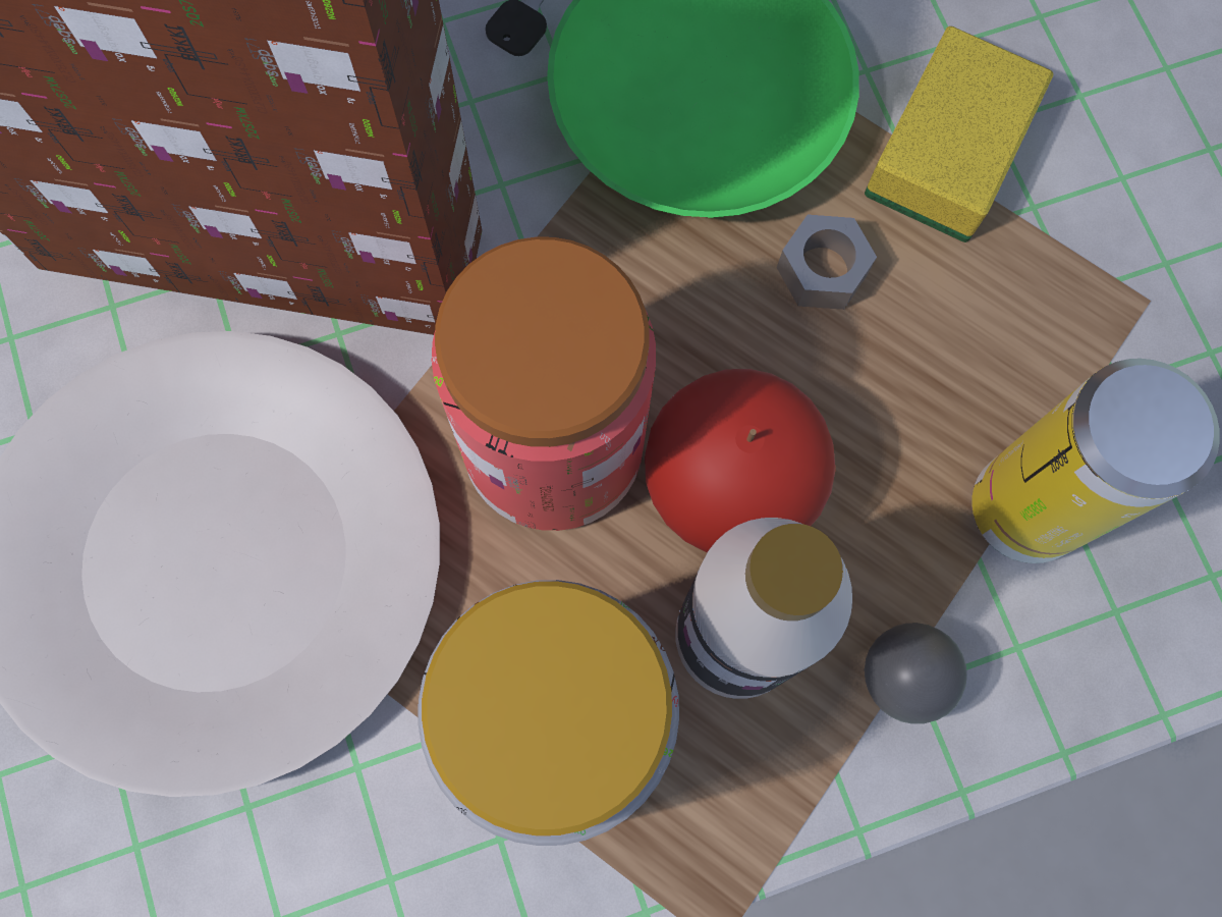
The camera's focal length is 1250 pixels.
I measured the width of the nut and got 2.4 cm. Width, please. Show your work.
Actual size ≈ 2.4 cm (given)
Answer: 2.4 cm
